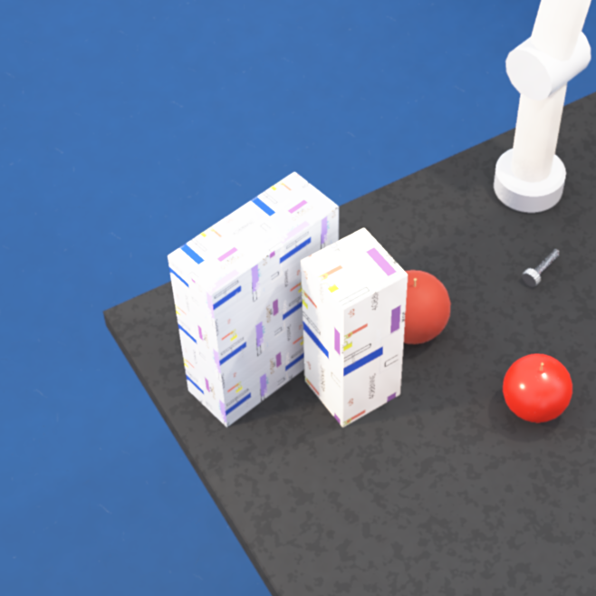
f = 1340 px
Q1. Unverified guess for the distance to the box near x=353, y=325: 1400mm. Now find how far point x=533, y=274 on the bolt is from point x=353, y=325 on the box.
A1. approx. 299mm

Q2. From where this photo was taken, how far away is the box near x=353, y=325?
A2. approx. 1216mm

